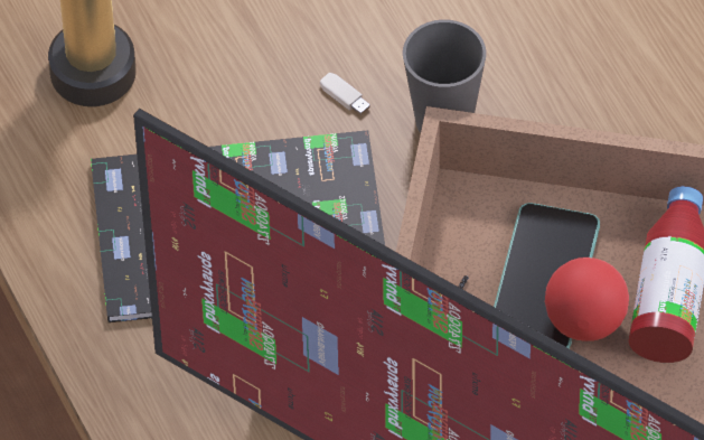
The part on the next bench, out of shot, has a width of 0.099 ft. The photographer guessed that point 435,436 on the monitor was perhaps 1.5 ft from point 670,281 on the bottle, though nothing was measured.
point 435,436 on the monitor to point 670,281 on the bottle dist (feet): 1.2
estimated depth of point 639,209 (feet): 13.5
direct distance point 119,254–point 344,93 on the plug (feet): 0.9
